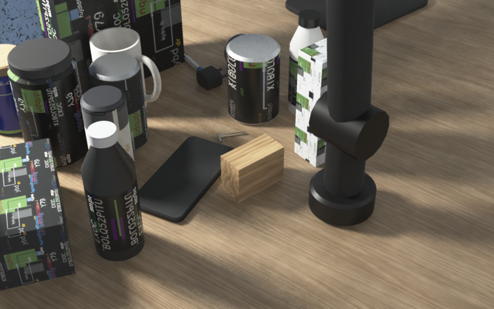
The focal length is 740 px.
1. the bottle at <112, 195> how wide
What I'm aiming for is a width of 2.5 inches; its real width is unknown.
2.2 inches, roughly.
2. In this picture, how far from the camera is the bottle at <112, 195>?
I'd say 30.9 inches.
